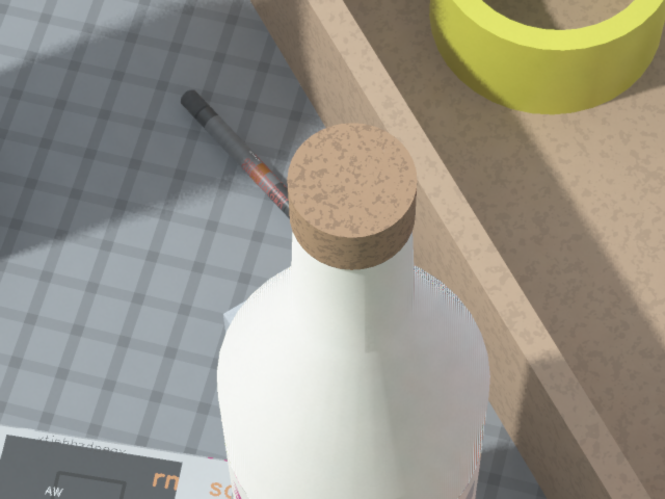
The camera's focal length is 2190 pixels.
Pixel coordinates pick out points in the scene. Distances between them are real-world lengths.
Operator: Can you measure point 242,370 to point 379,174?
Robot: 10.5cm
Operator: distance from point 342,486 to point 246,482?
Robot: 4.3cm
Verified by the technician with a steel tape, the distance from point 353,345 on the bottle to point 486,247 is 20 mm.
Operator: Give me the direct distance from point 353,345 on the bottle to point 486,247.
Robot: That 20 mm doesn't fit this picture. I'd estimate 20.5cm.
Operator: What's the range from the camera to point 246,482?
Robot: 62cm
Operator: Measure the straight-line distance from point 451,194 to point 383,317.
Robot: 22.1cm
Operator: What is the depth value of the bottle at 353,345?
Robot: 55cm
